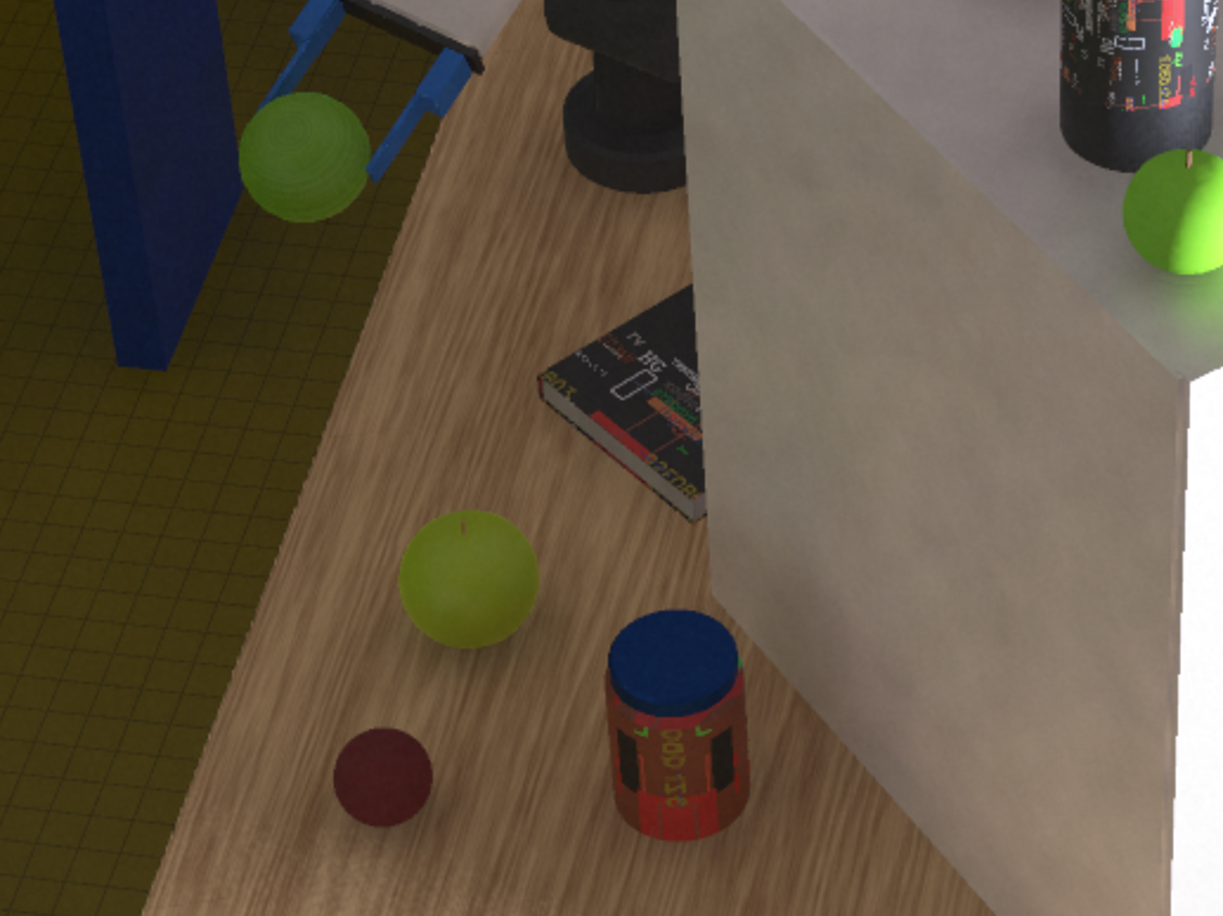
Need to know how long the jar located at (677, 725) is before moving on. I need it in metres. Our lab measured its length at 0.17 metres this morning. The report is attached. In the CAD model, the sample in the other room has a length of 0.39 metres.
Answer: The overall length of the jar located at (677, 725) works out to 0.17 metres.
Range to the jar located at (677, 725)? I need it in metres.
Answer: The jar located at (677, 725) is at a depth of 3.13 metres.
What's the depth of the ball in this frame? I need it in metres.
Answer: The depth of the ball is 3.18 metres.
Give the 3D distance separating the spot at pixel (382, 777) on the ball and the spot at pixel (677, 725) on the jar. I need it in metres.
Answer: A string stretched from the spot at pixel (382, 777) on the ball to the spot at pixel (677, 725) on the jar would measure 0.23 metres.
